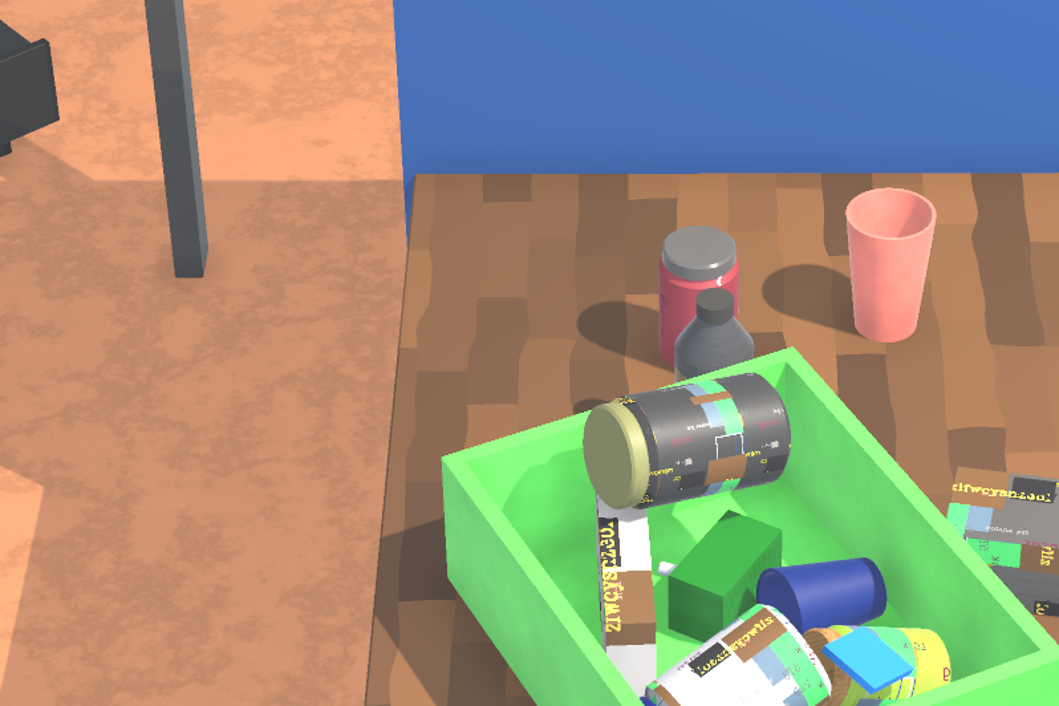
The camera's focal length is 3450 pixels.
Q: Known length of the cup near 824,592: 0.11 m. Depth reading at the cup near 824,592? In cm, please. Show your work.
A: Physical size ~ 11.0 cm (your figure)
Edges: (763, 604), (885, 590)
Size in pixels = sqrt((885 - 763)**2 + (604 - 590)**2) = 123 px
Distance from the camera = focal length * physical size / size in pixels = 3450 * 11.0 / 123 = 308.5 cm
